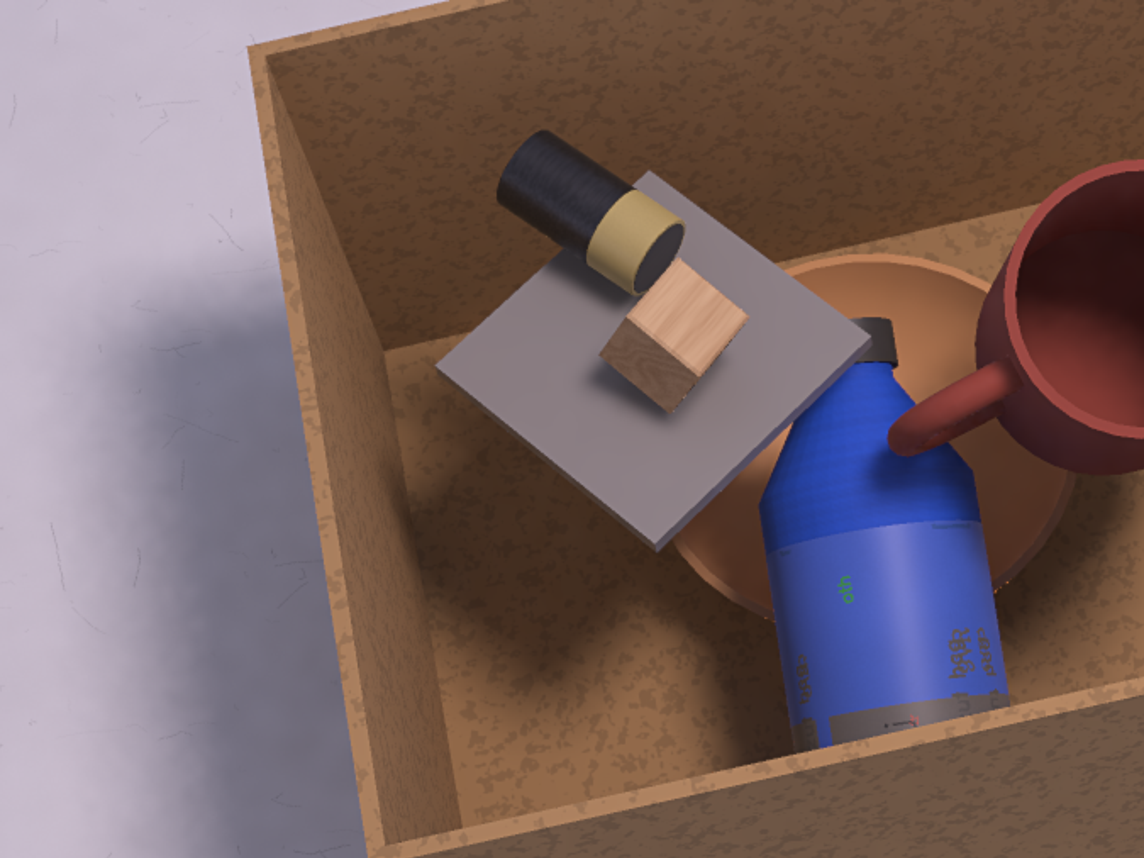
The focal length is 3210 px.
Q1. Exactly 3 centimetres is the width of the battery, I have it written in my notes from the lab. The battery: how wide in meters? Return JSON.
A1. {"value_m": 0.03}

